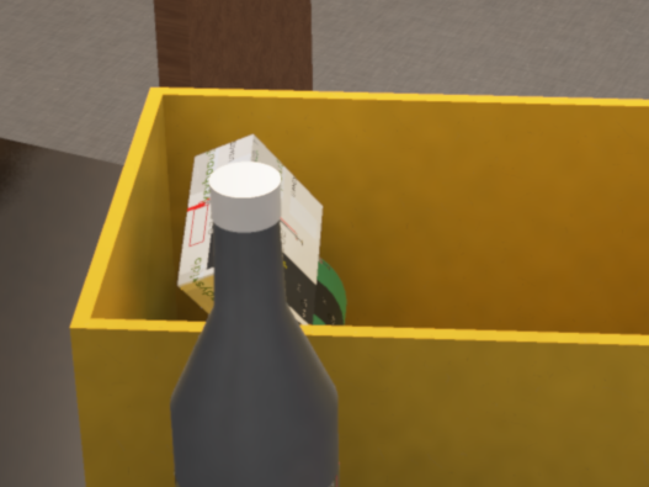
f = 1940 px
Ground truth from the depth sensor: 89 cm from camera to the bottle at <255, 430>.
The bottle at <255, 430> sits 89 cm from the camera.
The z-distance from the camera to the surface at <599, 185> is 124.4 cm.
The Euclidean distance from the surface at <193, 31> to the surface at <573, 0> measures 103.3 cm.
